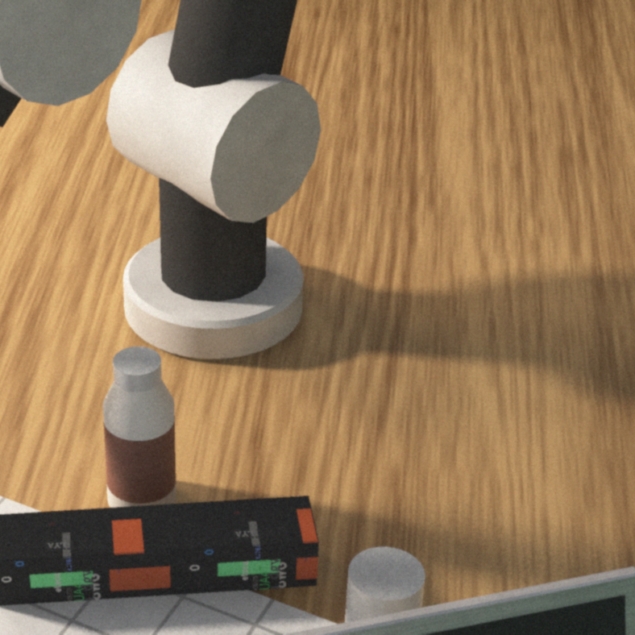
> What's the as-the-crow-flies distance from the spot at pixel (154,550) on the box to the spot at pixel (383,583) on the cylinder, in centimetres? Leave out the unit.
14
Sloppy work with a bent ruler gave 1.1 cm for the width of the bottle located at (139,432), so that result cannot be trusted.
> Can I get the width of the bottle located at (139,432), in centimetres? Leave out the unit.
4.4
